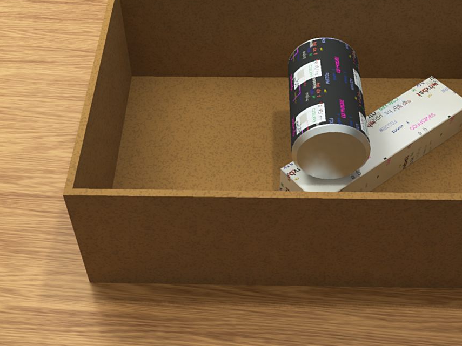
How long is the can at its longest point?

5.2 inches

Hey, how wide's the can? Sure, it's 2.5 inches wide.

2.5 inches

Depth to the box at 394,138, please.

25.7 inches

